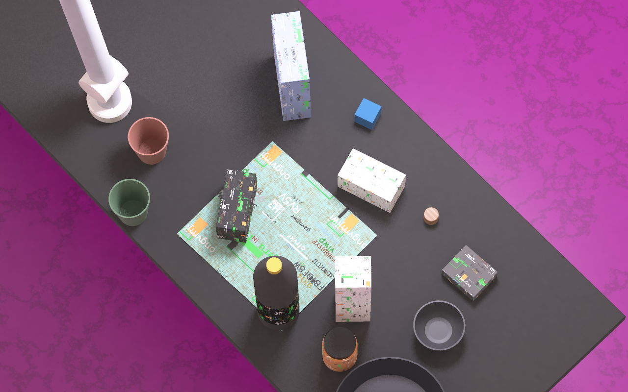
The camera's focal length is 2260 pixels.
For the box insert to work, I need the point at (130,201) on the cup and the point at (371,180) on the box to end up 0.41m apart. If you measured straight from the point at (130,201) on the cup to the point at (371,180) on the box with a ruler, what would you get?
~0.51m
